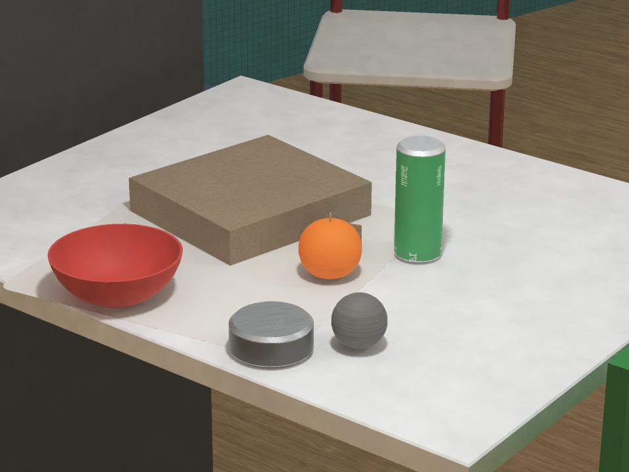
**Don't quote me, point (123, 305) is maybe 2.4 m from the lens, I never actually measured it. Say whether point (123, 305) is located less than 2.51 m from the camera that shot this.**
yes

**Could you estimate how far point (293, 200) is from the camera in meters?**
approximately 2.04 m

